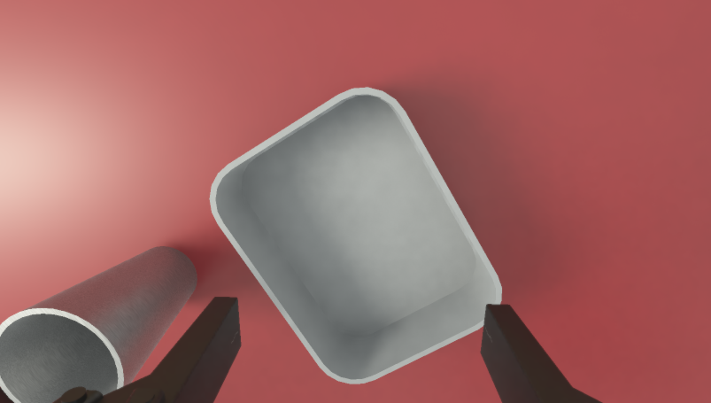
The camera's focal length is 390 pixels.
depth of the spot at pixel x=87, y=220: 30 centimeters
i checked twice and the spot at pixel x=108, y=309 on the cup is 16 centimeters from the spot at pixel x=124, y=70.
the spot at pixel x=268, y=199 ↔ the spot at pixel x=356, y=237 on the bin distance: 7 centimeters
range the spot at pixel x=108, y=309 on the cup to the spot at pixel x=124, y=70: 16 centimeters
